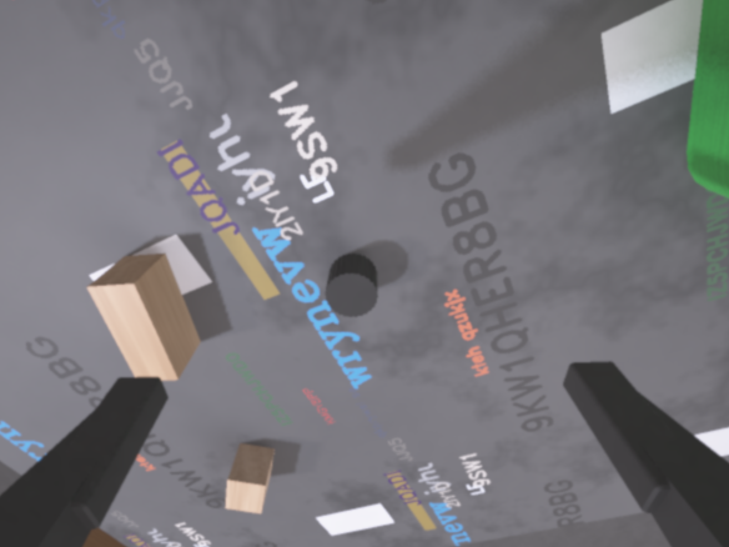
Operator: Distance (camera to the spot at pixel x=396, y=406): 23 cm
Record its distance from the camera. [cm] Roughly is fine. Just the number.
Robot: 23
